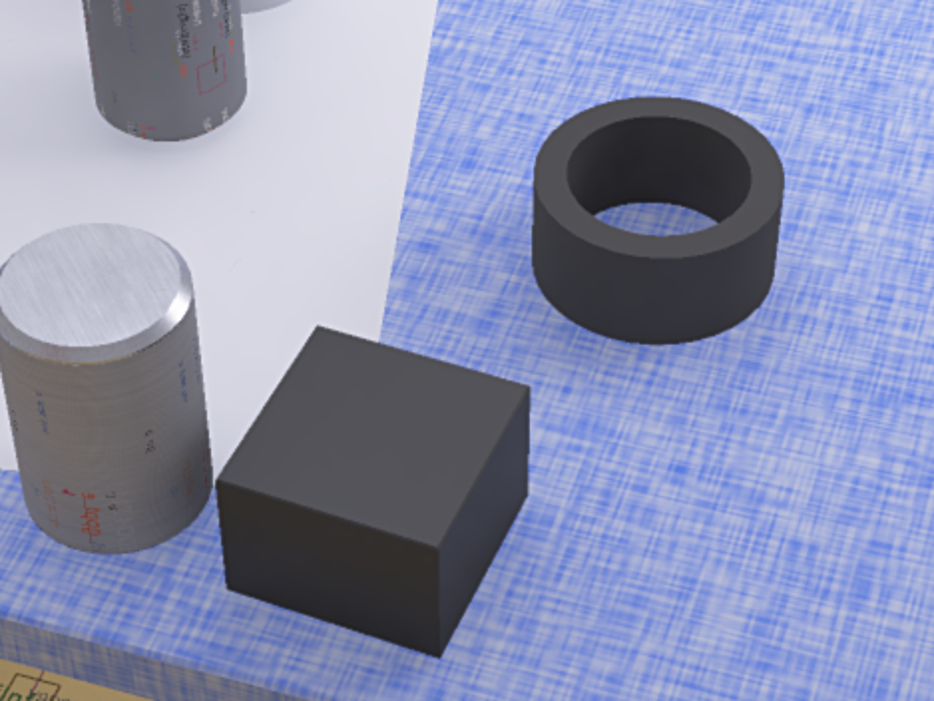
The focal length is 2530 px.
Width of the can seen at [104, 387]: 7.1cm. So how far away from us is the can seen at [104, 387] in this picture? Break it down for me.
Actual size = 7.1 cm, as given
Opposite edges: (6, 400), (202, 376)
Size in the image = √((202 − 6)² + (400 − 376)²) = 197 px
Distance = focal length × actual size ÷ size in the image = 2530 × 7.1 ÷ 197 = 91.2 cm
